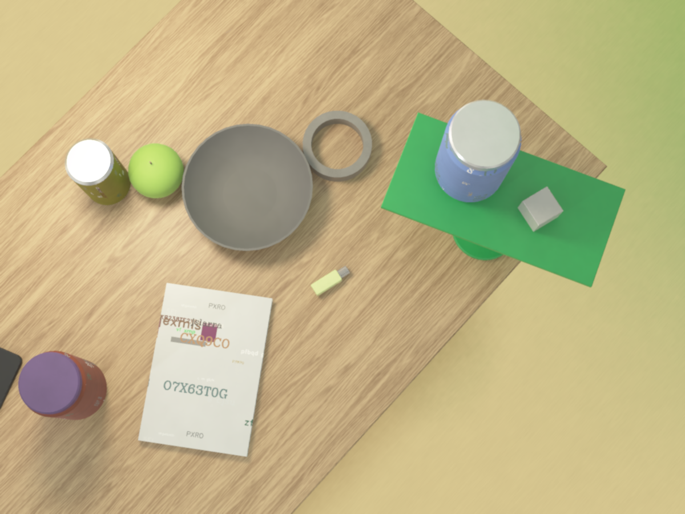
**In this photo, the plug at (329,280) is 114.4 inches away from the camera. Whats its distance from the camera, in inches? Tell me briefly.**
Depth: 114.4 inches.

